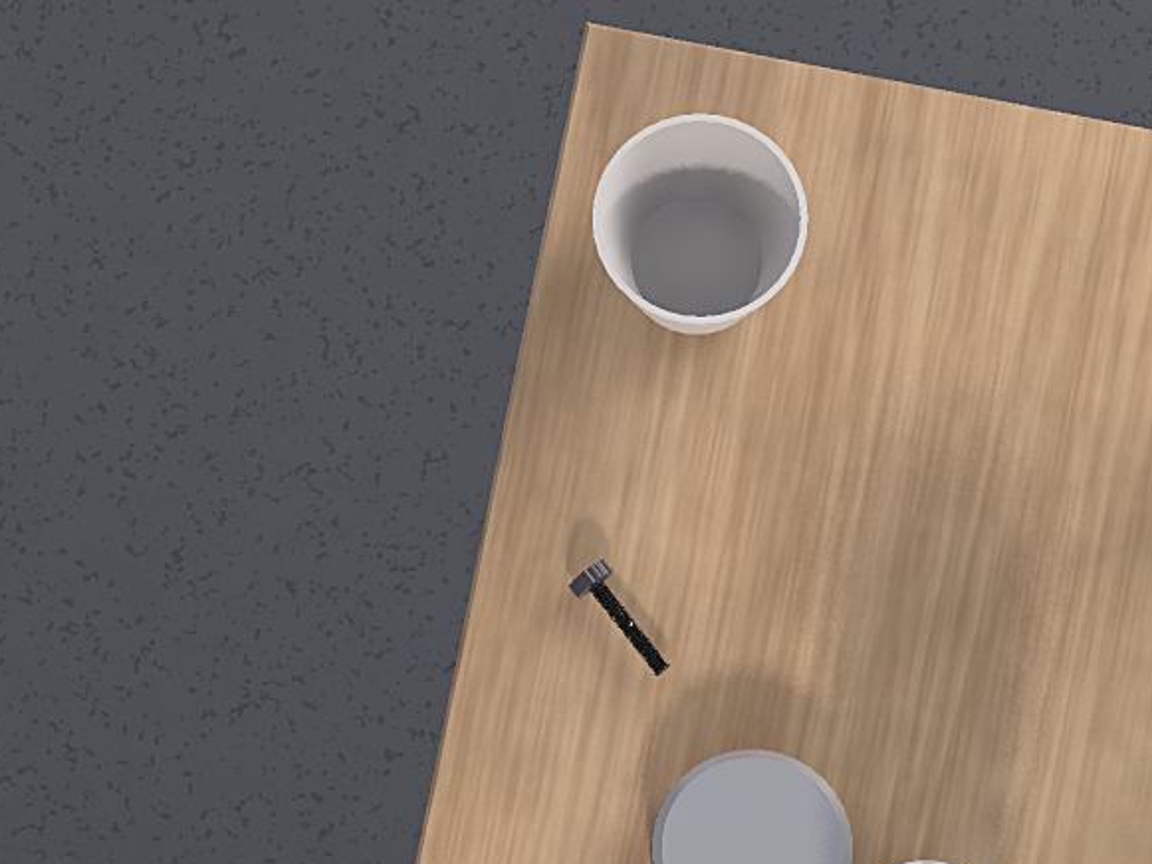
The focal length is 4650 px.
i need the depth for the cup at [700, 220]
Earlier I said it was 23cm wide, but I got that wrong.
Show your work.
Real size: about 9.4 cm
Opposite edges: (625, 144), (775, 294)
Size in pixels = sqrt((775 - 625)^2 + (294 - 144)^2) = 212 px
Depth = focal length * real size / size in pixels = 4650 * 9.4 / 212 = 206.2 cm
